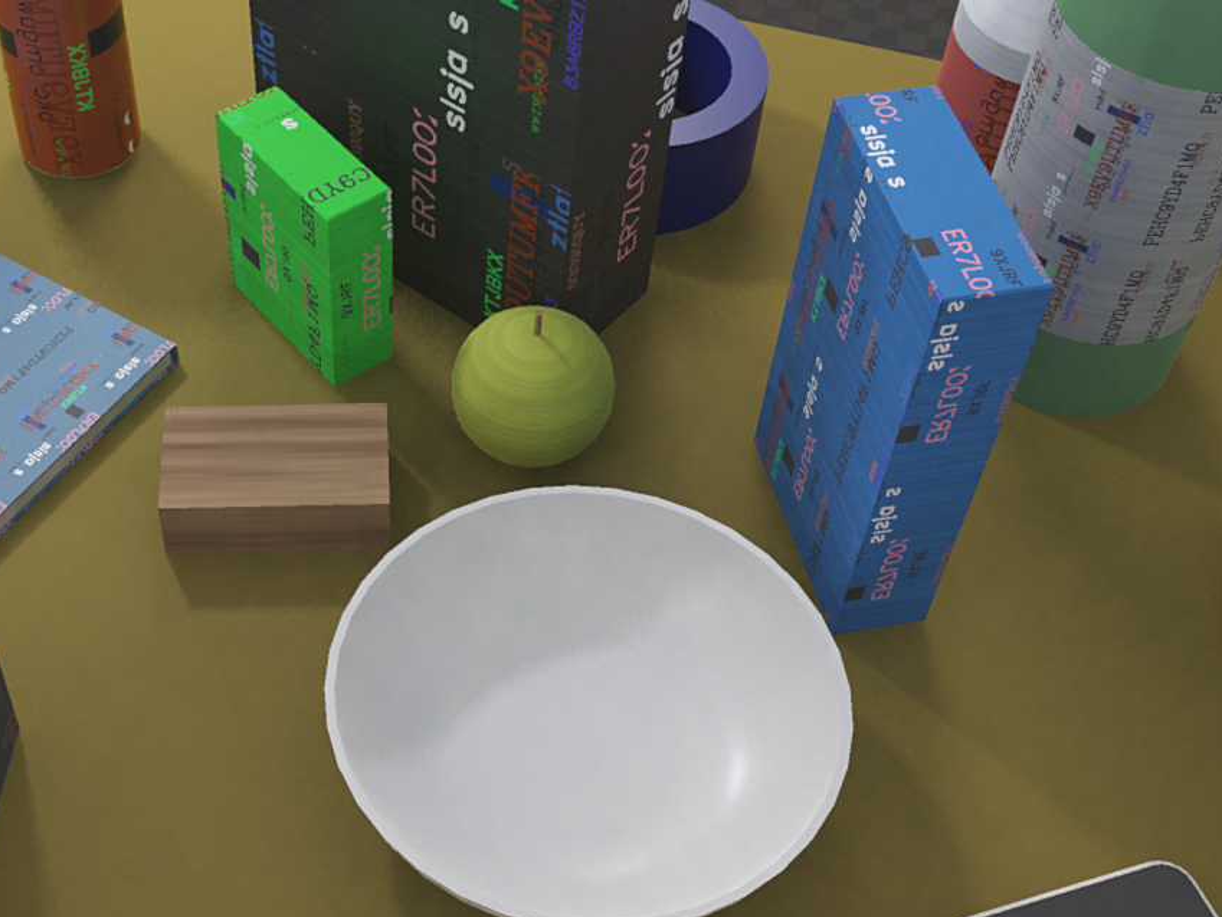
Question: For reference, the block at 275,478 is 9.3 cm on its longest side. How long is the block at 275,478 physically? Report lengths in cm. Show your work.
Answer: Physical span = 9.3 cm (given)
Answer: 9.3 cm
